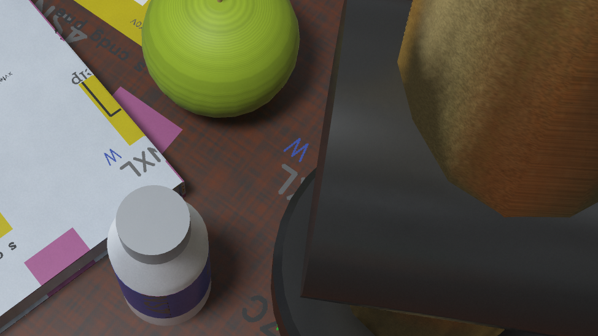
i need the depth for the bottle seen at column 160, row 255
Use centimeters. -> Approximately 39.7 cm.
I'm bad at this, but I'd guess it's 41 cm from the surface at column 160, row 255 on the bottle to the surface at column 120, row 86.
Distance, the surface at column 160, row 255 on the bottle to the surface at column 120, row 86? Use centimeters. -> Approximately 15.4 cm.
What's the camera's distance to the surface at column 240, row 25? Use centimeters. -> Approximately 46.1 cm.
